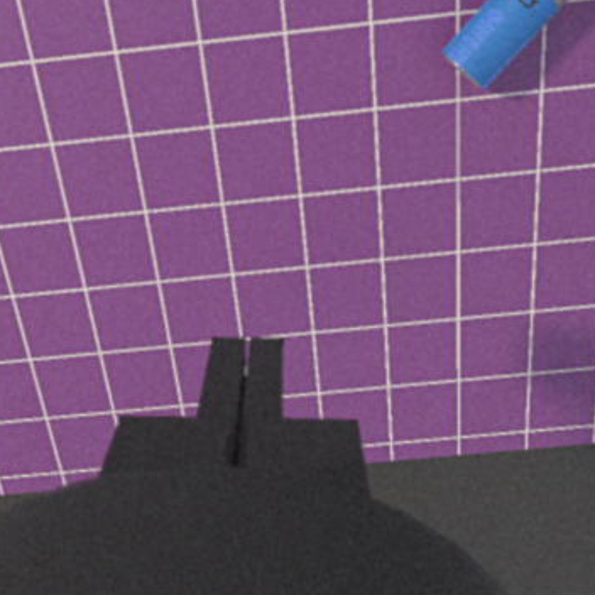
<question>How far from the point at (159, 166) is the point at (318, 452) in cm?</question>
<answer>11.6</answer>
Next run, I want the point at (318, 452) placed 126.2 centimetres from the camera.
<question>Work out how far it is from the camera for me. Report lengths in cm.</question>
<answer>10</answer>
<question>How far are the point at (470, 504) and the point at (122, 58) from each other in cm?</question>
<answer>18.2</answer>
